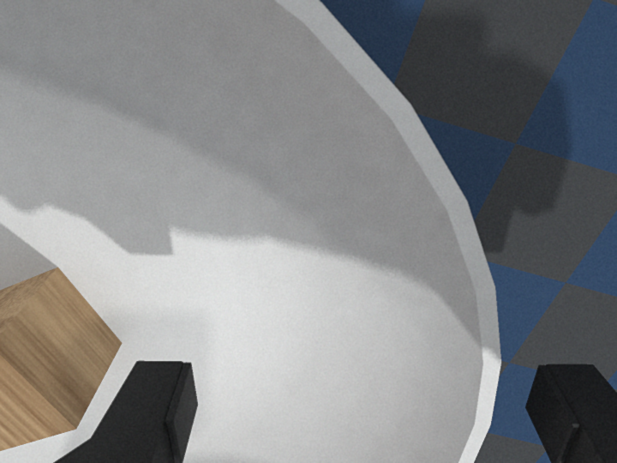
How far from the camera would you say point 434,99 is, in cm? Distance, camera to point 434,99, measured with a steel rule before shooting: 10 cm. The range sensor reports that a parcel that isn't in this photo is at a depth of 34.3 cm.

10

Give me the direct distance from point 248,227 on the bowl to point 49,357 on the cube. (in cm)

5.4

